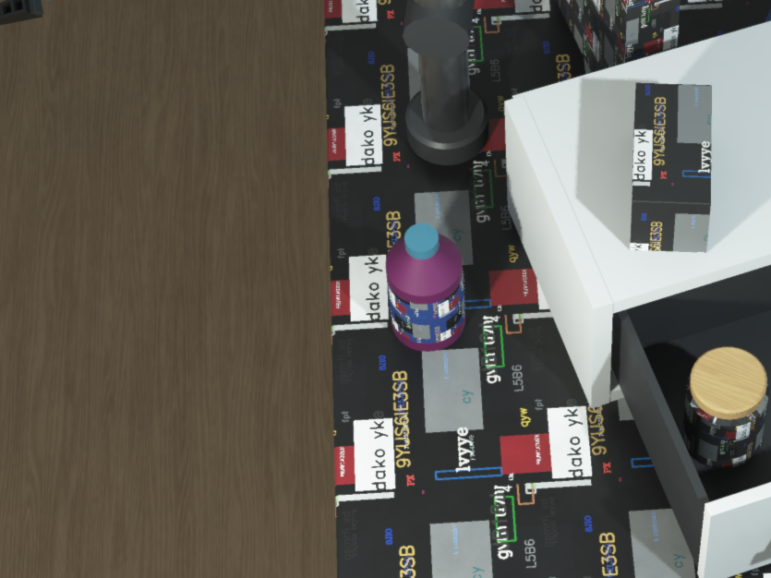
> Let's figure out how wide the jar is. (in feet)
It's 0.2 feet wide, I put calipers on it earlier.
0.2 feet
